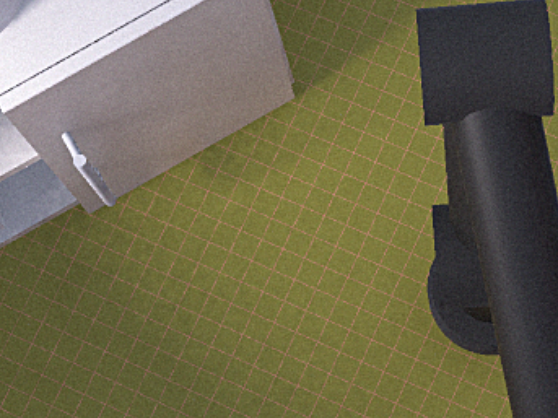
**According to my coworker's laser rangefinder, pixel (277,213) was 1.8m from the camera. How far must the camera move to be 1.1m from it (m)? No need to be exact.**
0.7m.

